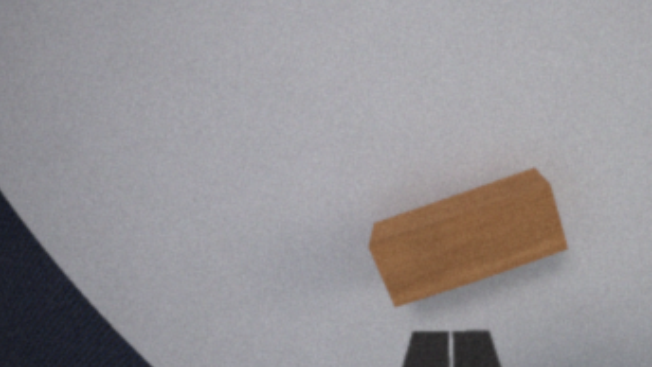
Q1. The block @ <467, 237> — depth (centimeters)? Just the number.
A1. 17.3

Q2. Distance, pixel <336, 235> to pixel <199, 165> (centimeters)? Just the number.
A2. 6.5

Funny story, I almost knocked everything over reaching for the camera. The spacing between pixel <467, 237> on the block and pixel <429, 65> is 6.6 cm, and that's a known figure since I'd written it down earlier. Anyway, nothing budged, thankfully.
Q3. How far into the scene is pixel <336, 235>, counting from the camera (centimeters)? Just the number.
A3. 20.8

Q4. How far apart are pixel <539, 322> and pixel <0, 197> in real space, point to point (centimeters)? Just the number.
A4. 120

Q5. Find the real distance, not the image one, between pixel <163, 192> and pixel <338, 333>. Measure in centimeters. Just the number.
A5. 10

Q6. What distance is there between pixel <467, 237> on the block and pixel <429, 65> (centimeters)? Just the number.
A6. 6.6

